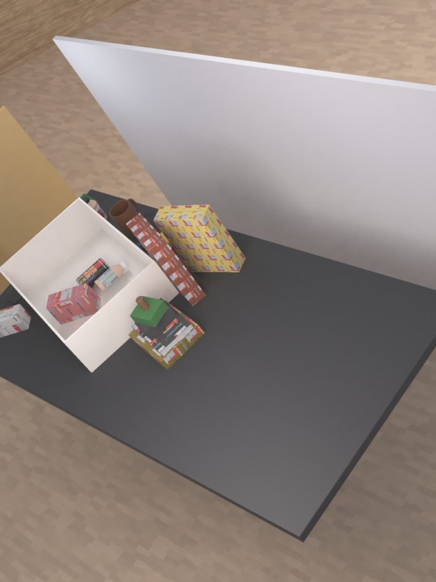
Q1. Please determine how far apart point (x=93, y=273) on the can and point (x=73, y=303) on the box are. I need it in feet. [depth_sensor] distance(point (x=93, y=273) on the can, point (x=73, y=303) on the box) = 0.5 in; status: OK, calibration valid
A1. Roughly 0.5 feet. The 0.5 in figure must have the wrong number or unit.

